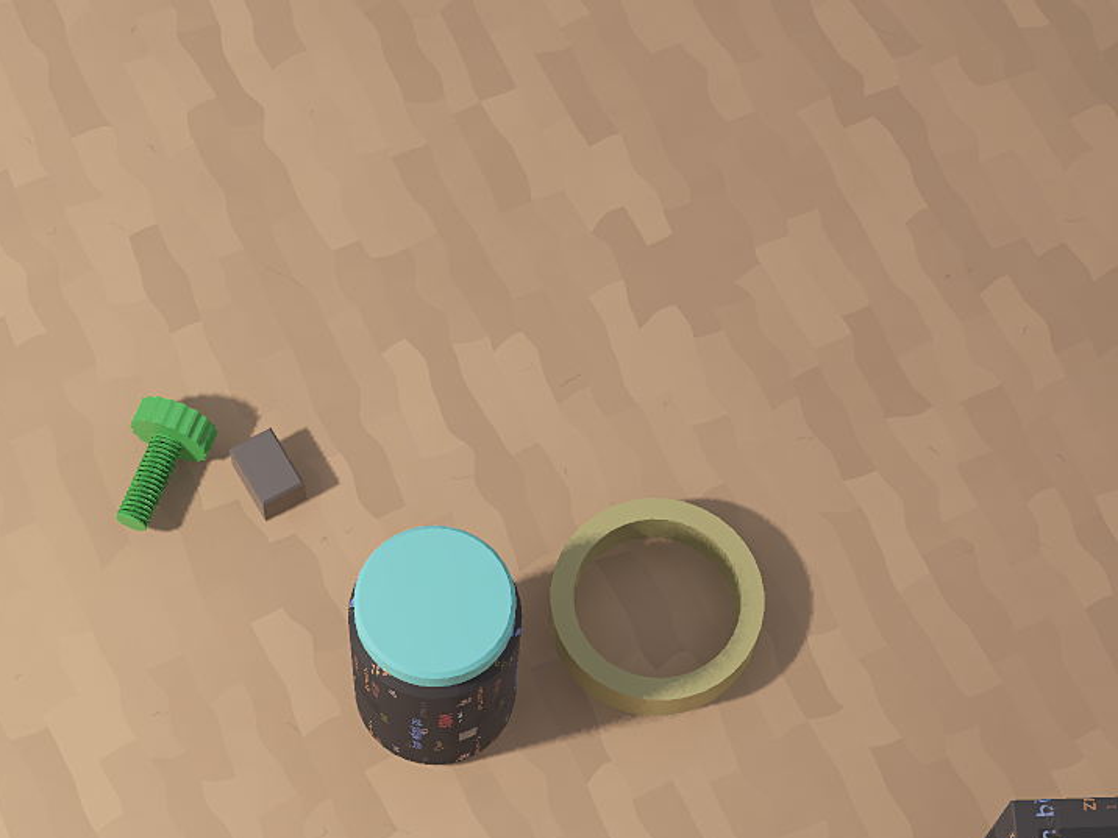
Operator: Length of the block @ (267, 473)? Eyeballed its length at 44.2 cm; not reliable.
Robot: It measures roughly 3.7 cm.
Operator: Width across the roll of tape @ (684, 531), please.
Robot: I'd estimate 9.6 cm.
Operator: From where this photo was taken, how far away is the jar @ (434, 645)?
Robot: Somewhere near 116.9 cm.
